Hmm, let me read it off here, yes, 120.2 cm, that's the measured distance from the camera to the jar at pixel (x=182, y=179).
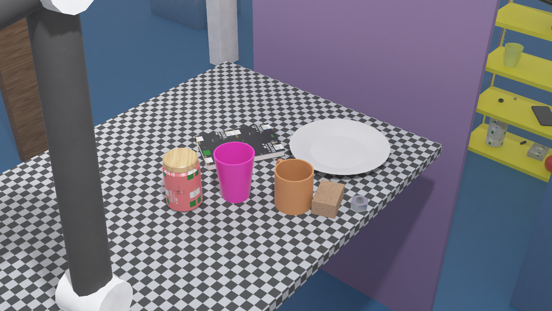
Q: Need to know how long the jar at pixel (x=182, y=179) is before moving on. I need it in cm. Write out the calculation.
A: Depth: about 120.2 cm (your figure)
Edge pixels: (179, 147), (184, 211)
Span in pixels = sqrt((184 - 179)^2 + (211 - 147)^2) = 64 px
Focal length: about 610 px
Actual span = depth * span in pixels / focal length = 120.2 * 64 / 610 = 12.6 cm
